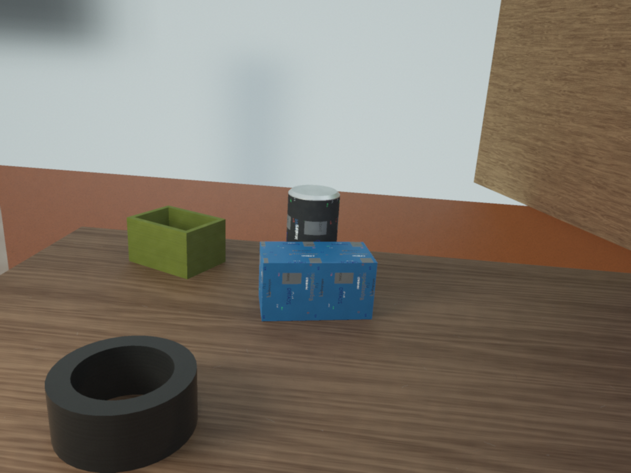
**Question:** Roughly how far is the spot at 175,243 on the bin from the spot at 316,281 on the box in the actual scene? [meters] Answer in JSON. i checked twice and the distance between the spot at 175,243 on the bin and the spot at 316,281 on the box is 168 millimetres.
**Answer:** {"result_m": 0.168}

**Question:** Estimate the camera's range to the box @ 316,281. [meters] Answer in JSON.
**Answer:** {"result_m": 0.484}

